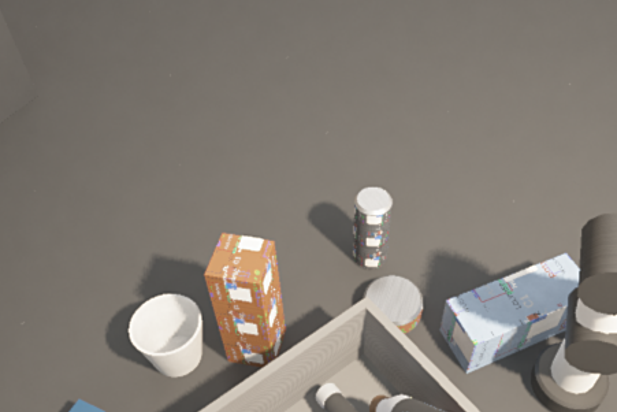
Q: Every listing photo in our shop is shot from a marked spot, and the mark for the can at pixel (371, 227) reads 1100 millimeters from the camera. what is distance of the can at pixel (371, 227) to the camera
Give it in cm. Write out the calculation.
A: Depth: about 110.0 cm, as given
Answer: 110.0 cm
